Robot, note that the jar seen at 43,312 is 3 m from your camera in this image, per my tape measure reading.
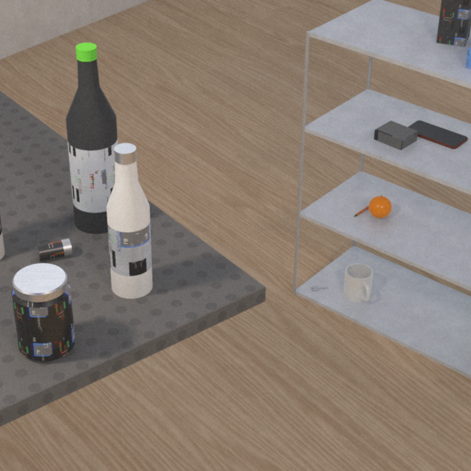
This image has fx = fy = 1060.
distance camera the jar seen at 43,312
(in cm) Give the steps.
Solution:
Depth = 300.0 cm, as given
Answer: 300.0 cm
